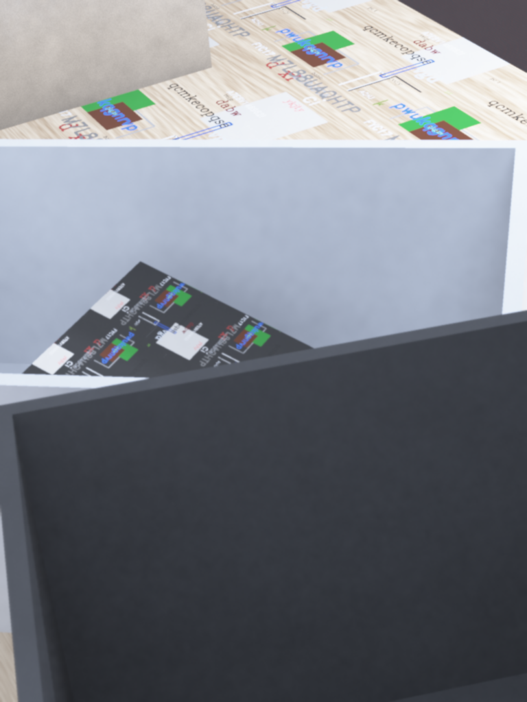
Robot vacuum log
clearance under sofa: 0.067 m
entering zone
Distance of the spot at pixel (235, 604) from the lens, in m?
0.741 m

